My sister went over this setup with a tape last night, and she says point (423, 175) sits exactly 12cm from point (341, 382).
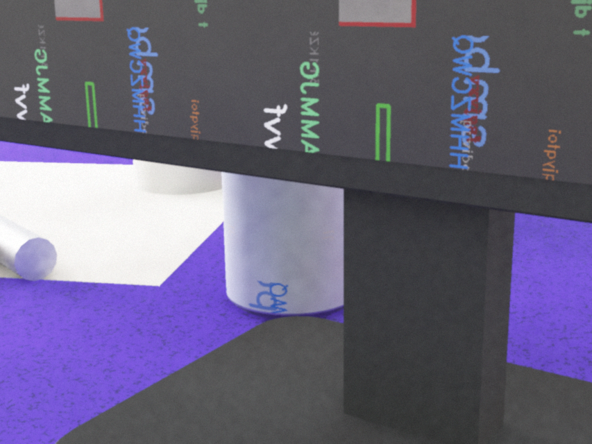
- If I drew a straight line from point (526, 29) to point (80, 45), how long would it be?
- 19.3cm
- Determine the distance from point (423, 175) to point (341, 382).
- 12cm
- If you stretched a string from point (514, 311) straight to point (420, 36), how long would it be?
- 23.7cm
